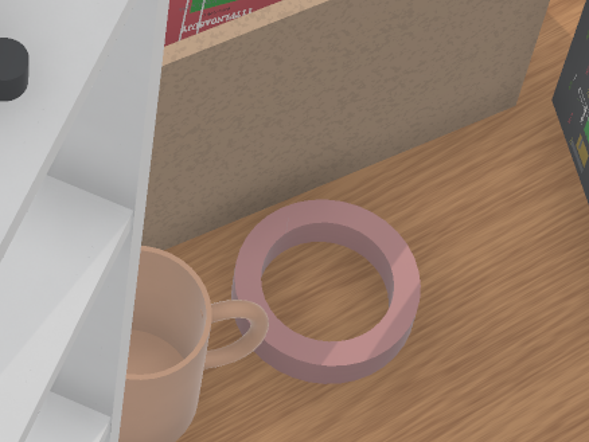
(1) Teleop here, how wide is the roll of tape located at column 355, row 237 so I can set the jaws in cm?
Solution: 10.4 cm.
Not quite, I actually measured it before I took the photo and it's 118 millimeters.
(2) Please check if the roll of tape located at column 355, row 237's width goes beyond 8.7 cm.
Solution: Yes.
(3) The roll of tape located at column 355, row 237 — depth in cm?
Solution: 190.4 cm.
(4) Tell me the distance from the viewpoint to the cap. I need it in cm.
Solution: 111.7 cm.
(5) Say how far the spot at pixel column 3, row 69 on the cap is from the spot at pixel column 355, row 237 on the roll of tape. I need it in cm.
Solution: 82.9 cm.
